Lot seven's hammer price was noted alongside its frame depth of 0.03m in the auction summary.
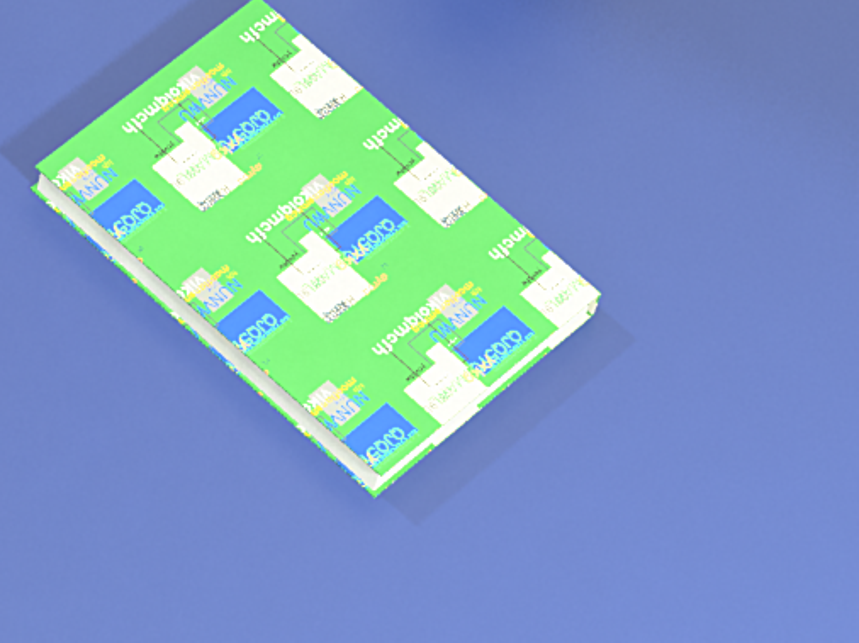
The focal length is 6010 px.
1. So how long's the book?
0.18m
